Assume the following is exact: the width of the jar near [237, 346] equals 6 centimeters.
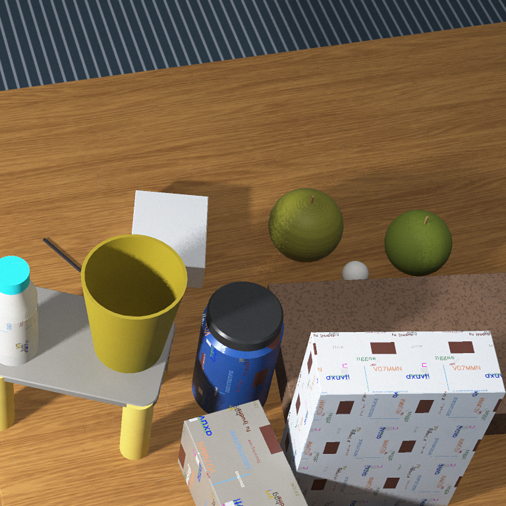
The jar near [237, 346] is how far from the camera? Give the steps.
Real size = 6.0 cm (your figure)
Edge pixels: (198, 342), (277, 355)
Apparent size = sqrt((277 - 198)^2 + (355 - 342)^2) = 80 px
Focal length ≈ 1310 px
Distance = focal length * real size / apparent size = 1310 * 6.0 / 80 = 98.2 cm
